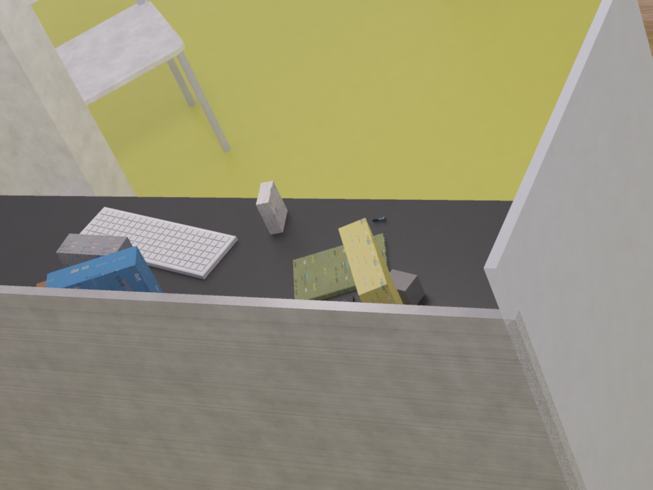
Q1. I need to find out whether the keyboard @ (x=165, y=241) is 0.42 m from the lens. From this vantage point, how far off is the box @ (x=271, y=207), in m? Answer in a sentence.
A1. The camera sees the box @ (x=271, y=207) at a depth of 3.48 m.

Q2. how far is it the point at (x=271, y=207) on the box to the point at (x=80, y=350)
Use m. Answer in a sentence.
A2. The straight-line distance between the point at (x=271, y=207) on the box and the point at (x=80, y=350) is 0.69 m.

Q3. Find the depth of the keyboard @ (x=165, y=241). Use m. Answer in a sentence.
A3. The keyboard @ (x=165, y=241) is at a depth of 3.62 m.

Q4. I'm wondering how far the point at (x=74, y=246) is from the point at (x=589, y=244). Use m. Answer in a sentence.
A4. Measured point to point, the point at (x=589, y=244) and the point at (x=74, y=246) are 1.2 m apart.

